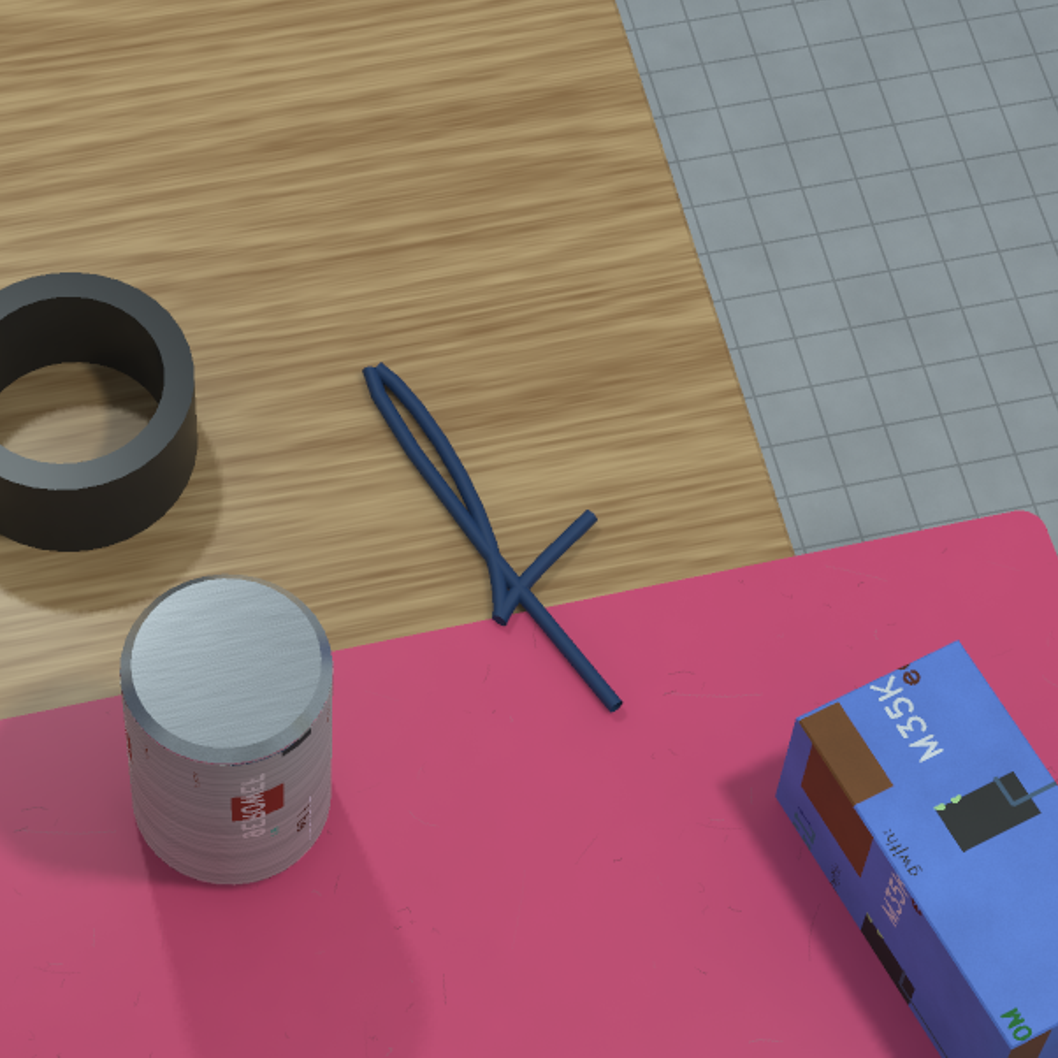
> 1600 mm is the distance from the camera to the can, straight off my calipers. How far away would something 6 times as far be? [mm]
9600 mm.
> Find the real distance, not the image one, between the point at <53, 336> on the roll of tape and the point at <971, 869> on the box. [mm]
566 mm.
